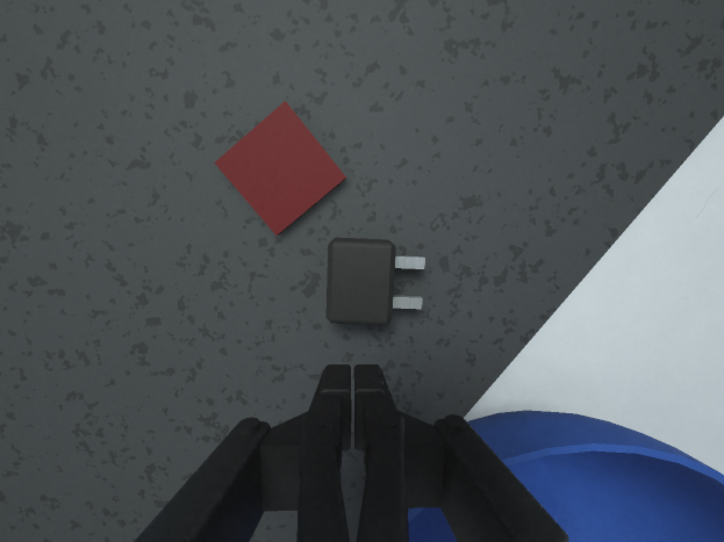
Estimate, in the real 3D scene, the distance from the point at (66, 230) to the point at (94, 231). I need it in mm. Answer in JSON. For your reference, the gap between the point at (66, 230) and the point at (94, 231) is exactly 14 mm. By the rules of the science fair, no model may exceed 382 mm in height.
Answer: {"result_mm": 14}
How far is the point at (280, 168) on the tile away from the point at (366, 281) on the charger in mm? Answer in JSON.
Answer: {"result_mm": 69}
